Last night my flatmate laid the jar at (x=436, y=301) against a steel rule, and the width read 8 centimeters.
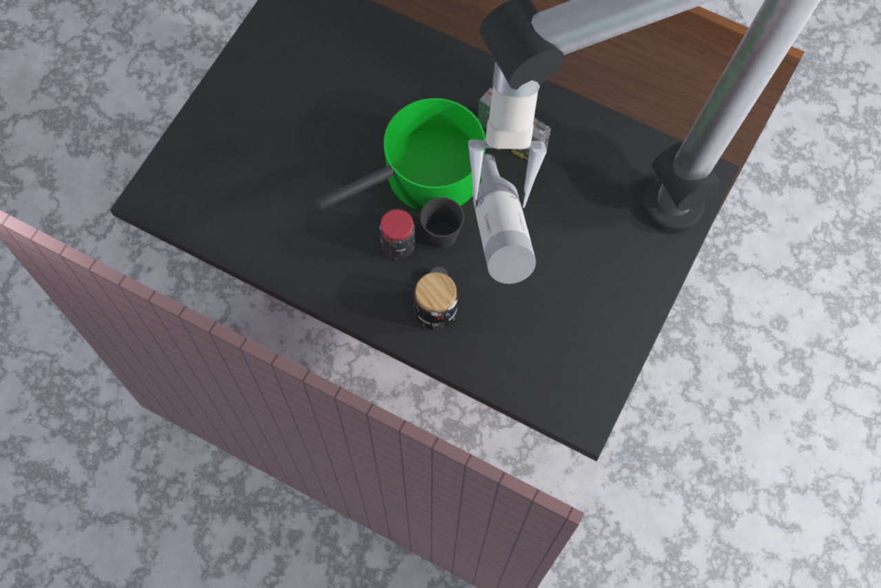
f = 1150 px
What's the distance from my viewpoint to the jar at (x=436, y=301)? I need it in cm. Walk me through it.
Real span ≈ 8.0 cm (given)
Edge pixels: (414, 301), (457, 301)
Span in the image = 457 − 414 = 43 px
Distance from the camera = focal length × real span ÷ span in the image = 1150 × 8.0 ÷ 43 = 214.0 cm
